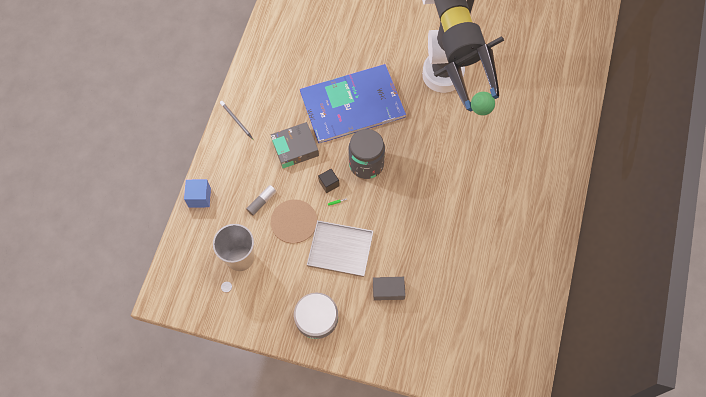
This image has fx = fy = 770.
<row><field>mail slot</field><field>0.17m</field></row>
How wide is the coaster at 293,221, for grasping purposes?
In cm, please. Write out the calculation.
Depth ≈ 157.5 cm
Endpoints: (271, 221), (316, 221)
Span in pixels = 316 - 271 = 45 px
Physical span = depth × span in pixels / focal length = 157.5 × 45 / 770 = 9.2 cm
